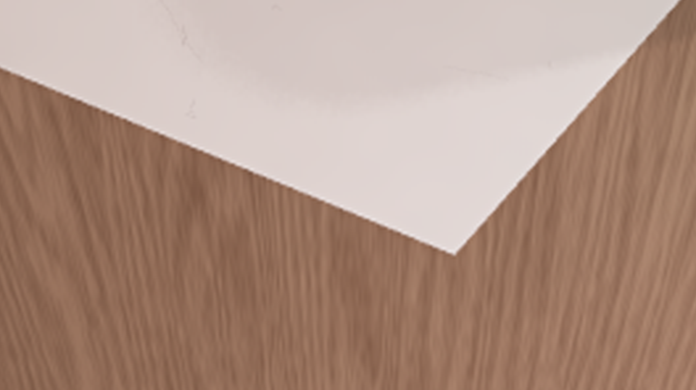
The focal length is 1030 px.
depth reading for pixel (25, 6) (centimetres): 26
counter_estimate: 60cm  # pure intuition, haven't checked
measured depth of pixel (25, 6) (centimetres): 26
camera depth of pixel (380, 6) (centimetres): 27
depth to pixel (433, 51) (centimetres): 28
